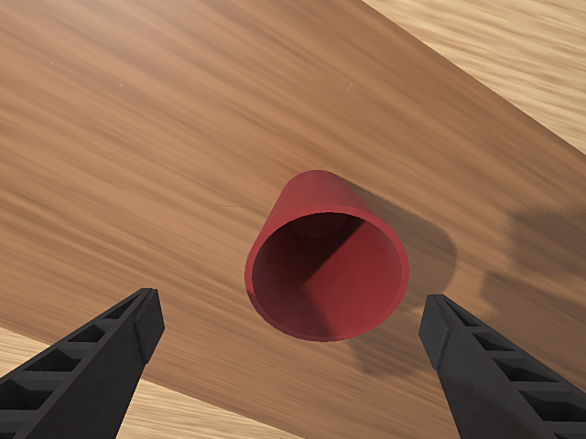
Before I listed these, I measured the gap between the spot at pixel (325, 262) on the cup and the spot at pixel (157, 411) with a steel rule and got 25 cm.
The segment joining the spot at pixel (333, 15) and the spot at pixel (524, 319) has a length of 27 cm.
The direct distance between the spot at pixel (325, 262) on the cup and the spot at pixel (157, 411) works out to 25 cm.
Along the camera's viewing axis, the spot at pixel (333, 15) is 18 cm out.
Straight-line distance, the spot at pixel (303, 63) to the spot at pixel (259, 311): 14 cm.
